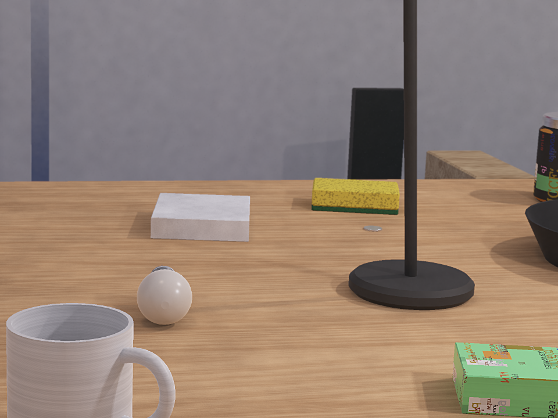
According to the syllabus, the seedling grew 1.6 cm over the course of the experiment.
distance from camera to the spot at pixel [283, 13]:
455.6 cm
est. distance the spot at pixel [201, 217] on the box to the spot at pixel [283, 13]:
331 cm
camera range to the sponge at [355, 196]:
148.9 cm
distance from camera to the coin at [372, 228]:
141.1 cm
